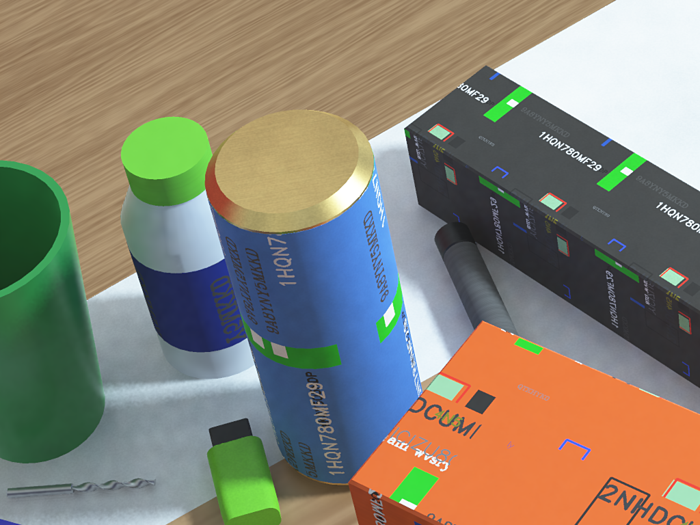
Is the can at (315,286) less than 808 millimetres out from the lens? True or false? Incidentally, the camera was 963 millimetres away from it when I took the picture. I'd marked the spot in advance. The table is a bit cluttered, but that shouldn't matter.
false

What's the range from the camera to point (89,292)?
~2612 millimetres

